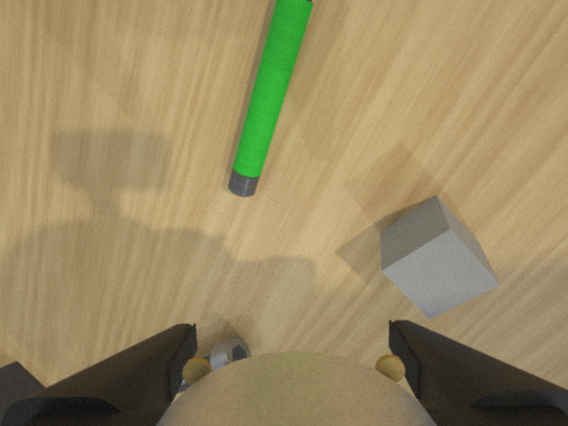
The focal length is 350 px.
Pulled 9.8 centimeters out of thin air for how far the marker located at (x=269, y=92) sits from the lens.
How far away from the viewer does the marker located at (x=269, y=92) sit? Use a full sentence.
Measured from the camera, the marker located at (x=269, y=92) is 13.7 centimeters away.
